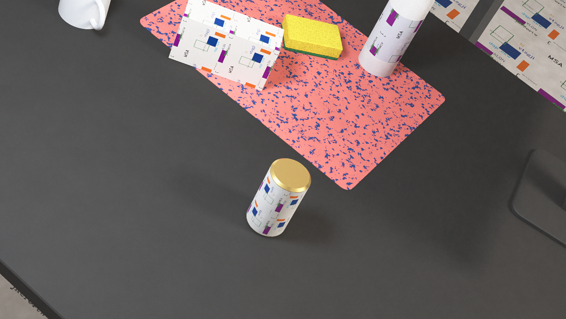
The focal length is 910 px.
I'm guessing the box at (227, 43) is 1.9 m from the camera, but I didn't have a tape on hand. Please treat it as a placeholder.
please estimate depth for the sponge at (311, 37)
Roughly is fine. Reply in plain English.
Roughly 1.8 m from the viewpoint.

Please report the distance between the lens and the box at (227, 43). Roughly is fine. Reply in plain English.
Roughly 1.6 m from the viewpoint.

